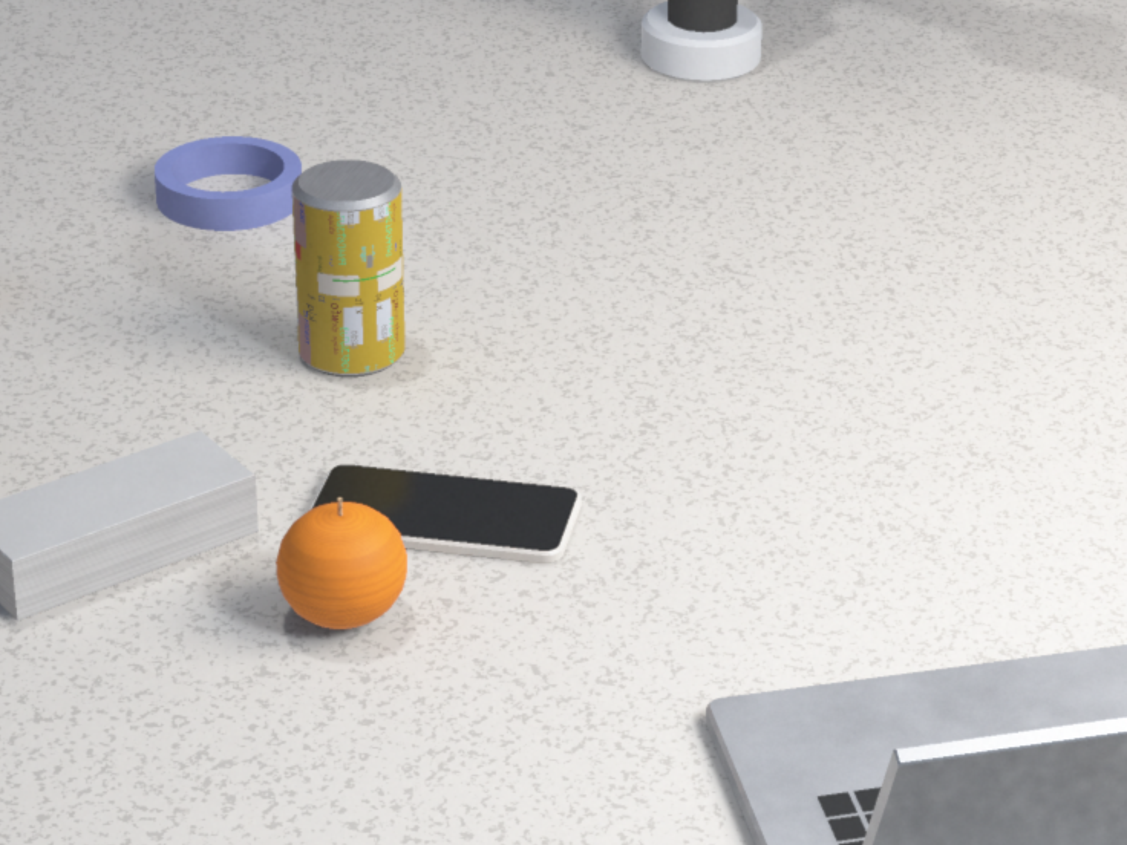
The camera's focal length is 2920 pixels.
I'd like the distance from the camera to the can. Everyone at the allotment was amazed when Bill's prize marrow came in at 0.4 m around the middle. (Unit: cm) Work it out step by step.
True span ≈ 6.4 cm
Edges: (295, 269), (401, 267)
Apparent span = √((401 − 295)² + (269 − 267)²) = 106 px
Depth = focal length × true span ÷ apparent span = 2920 × 6.4 ÷ 106 = 176.3 cm
